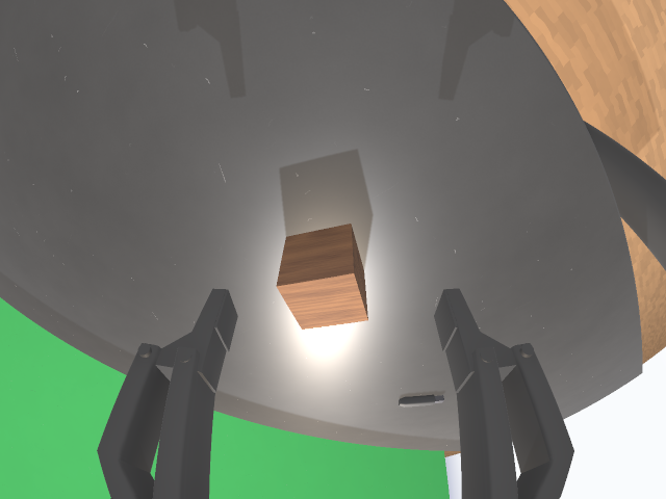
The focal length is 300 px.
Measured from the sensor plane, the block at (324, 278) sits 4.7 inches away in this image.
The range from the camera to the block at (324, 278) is 4.7 inches.
